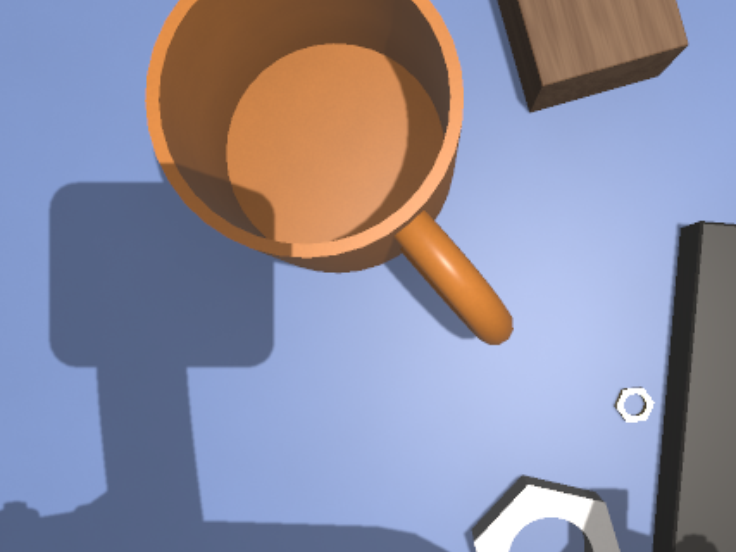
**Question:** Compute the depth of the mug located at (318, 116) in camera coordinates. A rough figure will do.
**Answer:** about 34 cm

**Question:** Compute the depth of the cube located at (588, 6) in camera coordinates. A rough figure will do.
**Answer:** about 30 cm

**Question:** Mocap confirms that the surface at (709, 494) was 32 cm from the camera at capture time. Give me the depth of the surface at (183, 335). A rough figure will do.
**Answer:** about 36 cm

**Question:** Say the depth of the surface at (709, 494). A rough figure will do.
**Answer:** 32 cm

